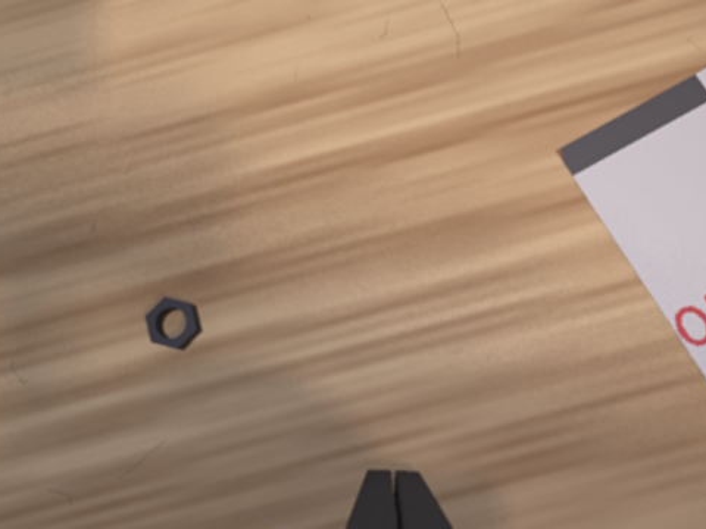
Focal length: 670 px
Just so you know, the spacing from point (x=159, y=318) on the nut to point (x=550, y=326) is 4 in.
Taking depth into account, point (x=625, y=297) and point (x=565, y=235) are 0.9 in apart.
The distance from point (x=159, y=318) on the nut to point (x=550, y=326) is 4 in.
